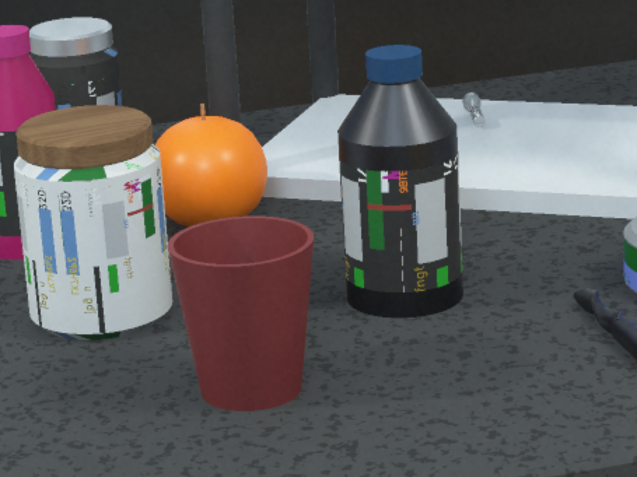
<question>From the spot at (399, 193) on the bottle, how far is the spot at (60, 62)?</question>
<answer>35 cm.</answer>
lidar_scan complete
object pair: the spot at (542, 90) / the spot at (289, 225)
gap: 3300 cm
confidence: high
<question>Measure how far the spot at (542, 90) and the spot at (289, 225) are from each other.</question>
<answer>About 53.3 cm, going by the photo. Is 3300 cm a typo?</answer>
